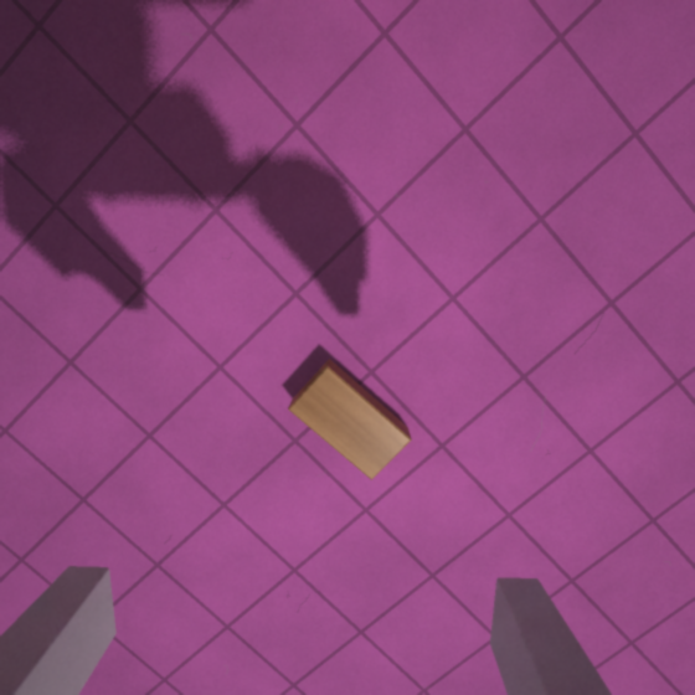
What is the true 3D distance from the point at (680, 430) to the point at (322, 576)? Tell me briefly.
roughly 20.2 centimetres
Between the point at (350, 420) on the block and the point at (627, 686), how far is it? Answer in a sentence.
I'd say 23 centimetres.
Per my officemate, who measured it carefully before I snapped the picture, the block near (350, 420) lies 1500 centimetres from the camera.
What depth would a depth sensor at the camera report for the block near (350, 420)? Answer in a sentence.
About 21.5 centimetres, going by the photo. Is 1500 centimetres a typo?
